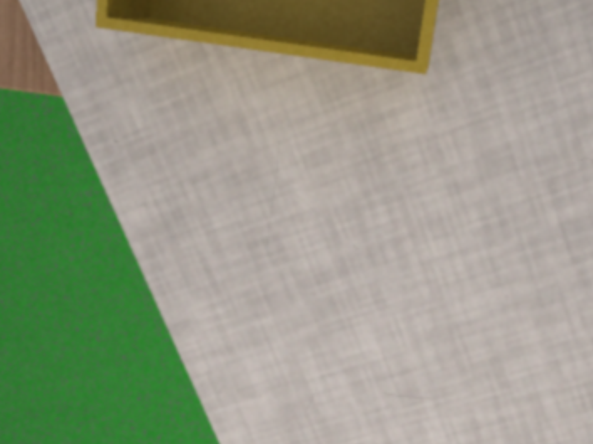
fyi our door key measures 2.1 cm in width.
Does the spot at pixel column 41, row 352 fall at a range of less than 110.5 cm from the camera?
no
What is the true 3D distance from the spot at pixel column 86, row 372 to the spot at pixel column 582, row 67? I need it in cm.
143.3 cm
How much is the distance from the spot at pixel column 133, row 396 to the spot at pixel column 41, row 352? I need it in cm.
22.2 cm
